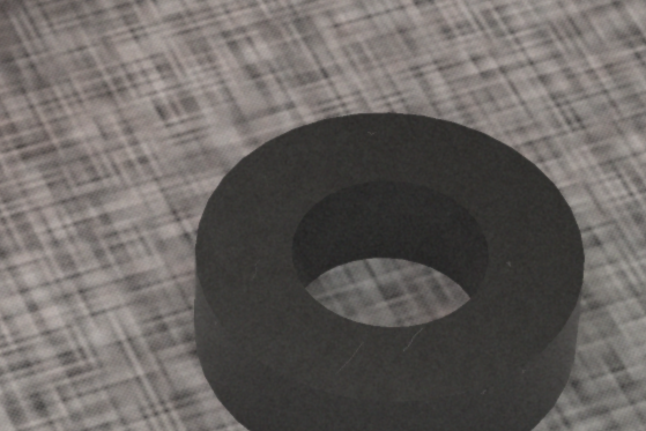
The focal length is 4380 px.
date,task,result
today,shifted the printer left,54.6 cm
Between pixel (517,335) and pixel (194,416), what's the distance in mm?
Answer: ~55 millimeters
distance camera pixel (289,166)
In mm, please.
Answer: ~722 millimeters
